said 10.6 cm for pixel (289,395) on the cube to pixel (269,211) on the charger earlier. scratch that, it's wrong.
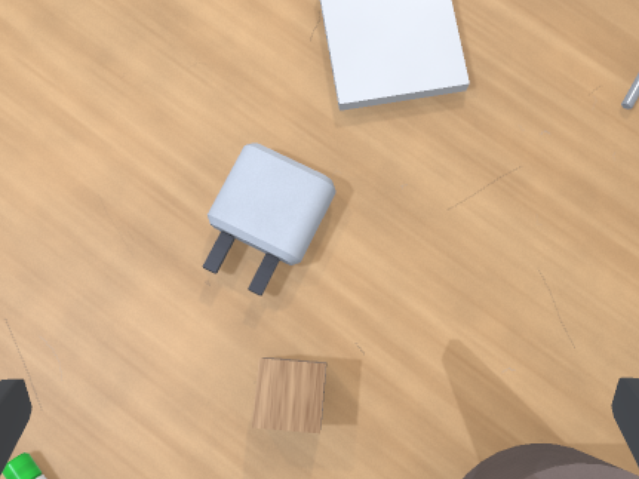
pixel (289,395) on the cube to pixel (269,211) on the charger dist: 7.6 cm
